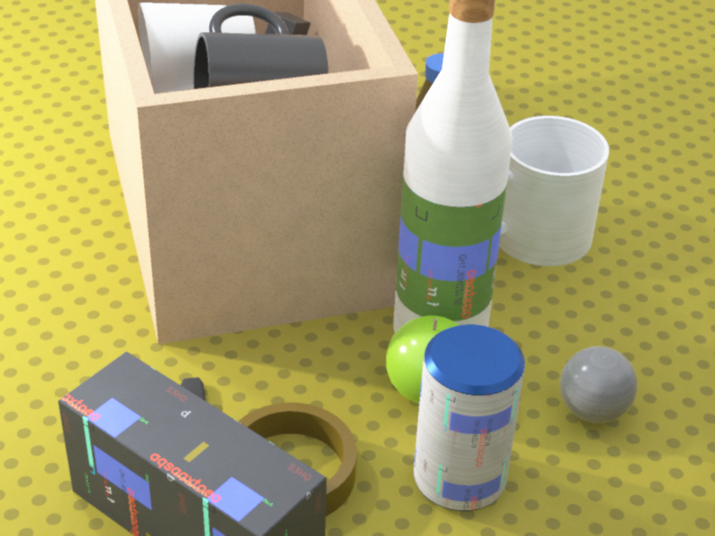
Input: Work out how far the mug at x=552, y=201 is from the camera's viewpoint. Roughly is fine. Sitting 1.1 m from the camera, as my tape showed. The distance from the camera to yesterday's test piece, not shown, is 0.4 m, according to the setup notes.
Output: 1.1 m
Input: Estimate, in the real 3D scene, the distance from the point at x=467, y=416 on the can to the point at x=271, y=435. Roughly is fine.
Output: 0.18 m
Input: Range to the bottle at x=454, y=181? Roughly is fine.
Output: 0.94 m
